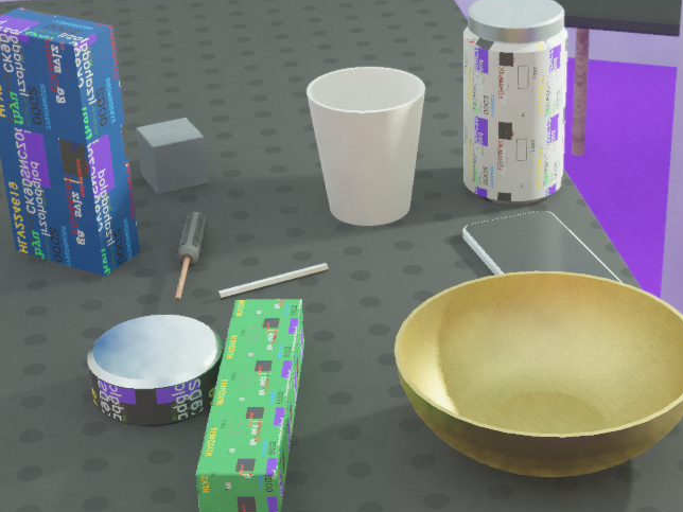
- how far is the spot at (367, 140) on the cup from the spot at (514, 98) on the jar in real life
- 11.8 centimetres
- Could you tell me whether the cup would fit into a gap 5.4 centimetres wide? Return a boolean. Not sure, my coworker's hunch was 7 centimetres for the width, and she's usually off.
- false
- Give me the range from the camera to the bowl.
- 98.1 centimetres
